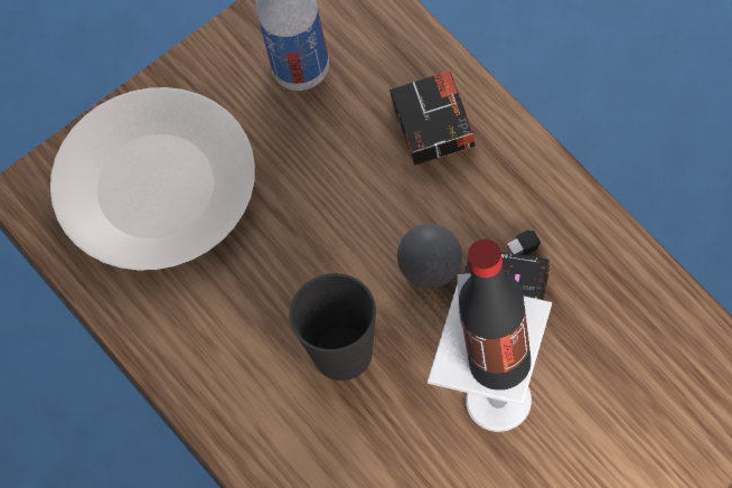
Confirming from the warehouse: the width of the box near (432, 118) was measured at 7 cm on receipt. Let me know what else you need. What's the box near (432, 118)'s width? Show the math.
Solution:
Real span: about 7.0 cm (given)
No estimate is needed, so the answer is 7.0 cm.
